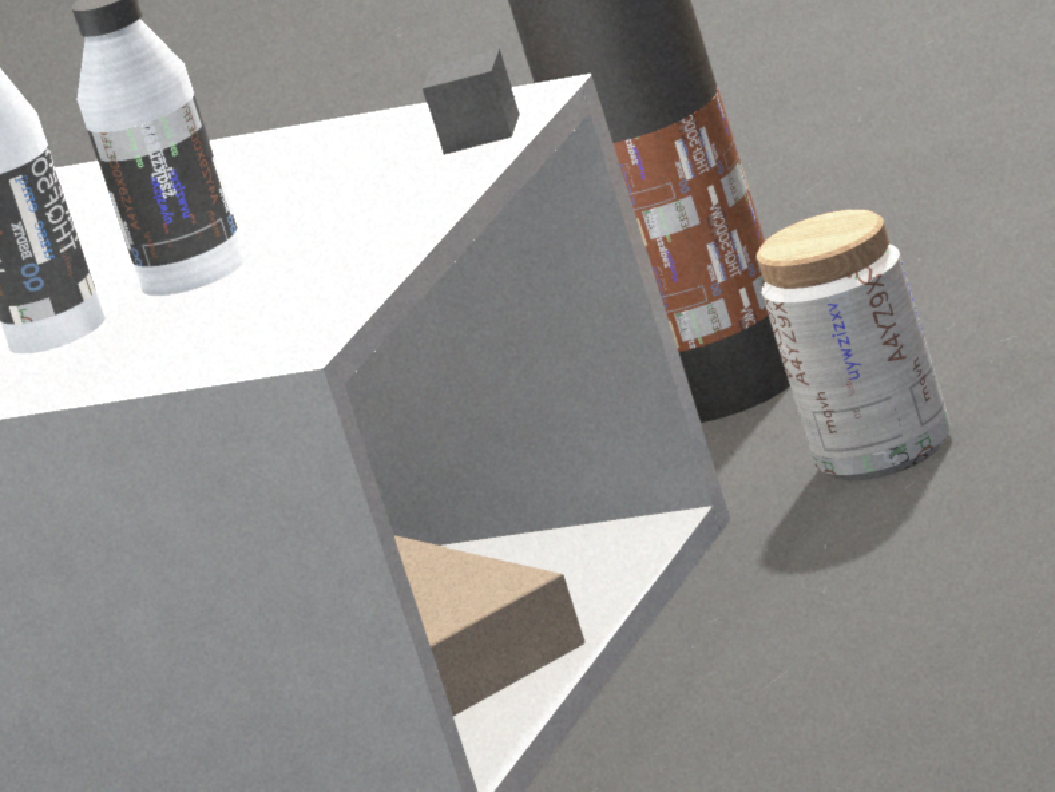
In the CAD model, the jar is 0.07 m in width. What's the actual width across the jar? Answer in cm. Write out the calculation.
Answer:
True size = 7.0 cm (from the question)
So the width is 7.0 cm.
